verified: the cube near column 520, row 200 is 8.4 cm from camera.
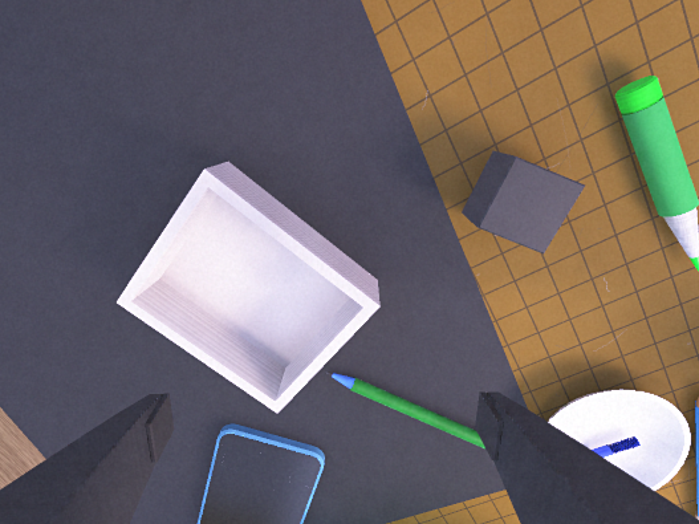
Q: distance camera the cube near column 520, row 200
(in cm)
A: 8.4 cm
